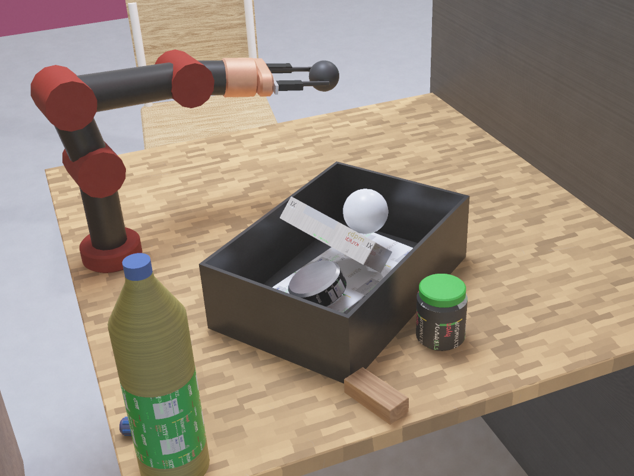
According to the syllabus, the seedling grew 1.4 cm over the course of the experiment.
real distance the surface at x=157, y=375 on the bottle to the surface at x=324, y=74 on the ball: 76.6 cm
